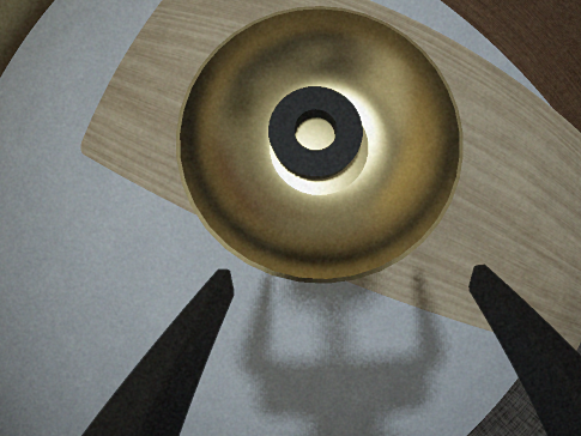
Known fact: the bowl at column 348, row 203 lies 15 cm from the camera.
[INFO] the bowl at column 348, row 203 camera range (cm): 15
